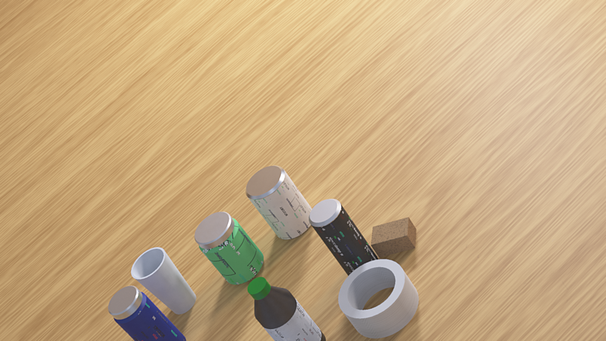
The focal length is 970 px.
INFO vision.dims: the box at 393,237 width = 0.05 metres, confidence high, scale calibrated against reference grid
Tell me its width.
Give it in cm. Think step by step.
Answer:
Real size = 5.0 cm (as stated)
Answer: 5.0 cm
